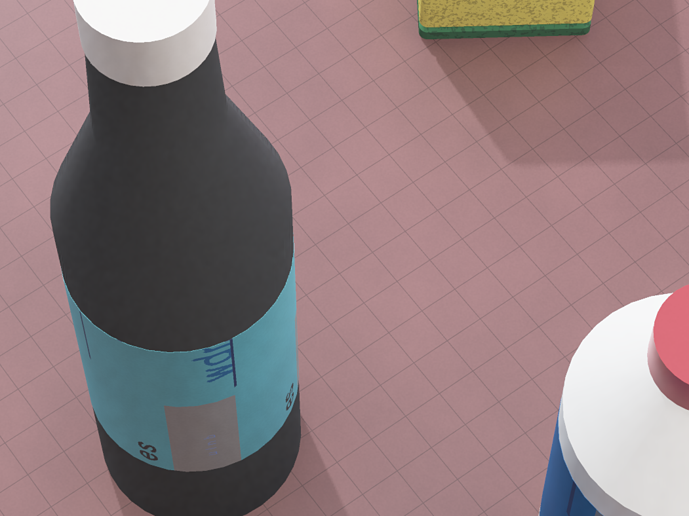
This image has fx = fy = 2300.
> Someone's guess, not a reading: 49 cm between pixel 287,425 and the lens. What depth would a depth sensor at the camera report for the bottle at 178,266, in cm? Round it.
55 cm
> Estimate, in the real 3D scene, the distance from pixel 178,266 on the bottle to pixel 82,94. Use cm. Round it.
21 cm
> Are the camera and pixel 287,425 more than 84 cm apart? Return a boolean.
false
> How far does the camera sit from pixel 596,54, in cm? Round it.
76 cm
